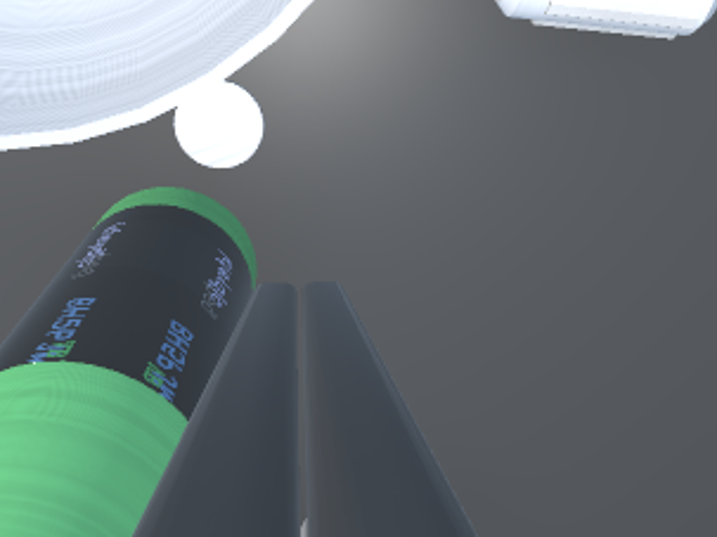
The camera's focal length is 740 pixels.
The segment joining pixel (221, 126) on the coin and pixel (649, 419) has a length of 6.4 in.
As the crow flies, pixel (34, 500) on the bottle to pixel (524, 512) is 7.7 in.
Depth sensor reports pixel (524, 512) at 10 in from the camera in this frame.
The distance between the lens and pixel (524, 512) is 10 in.
